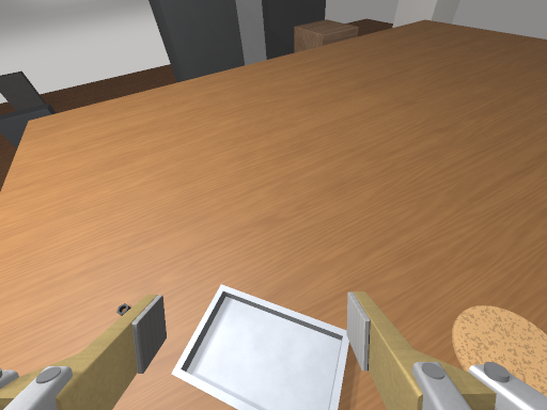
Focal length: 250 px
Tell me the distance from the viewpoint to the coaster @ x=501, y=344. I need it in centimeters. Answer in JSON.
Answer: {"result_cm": 25.1}
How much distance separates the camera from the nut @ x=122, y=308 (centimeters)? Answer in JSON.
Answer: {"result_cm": 30.8}
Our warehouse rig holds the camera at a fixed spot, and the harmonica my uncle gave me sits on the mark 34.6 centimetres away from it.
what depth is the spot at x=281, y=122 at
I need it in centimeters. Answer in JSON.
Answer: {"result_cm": 60.7}
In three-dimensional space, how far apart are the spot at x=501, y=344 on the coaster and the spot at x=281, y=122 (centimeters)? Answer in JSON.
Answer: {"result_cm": 54.2}
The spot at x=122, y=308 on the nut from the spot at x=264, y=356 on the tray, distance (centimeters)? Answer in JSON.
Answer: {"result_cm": 18.9}
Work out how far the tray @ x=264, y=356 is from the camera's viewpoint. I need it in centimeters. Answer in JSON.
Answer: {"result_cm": 26.1}
